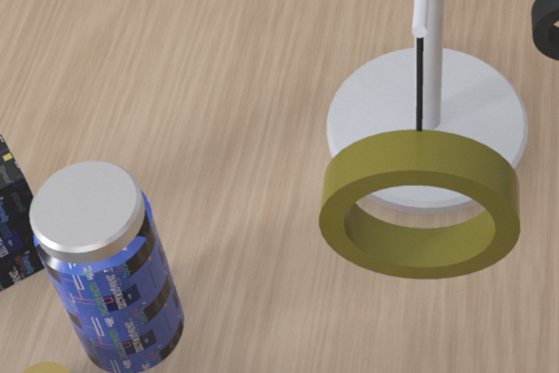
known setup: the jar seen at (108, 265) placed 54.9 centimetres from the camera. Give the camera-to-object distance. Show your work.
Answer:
Distance from the camera = 54.9 cm (from the question)
There's nothing to calculate: the depth is 54.9 cm.
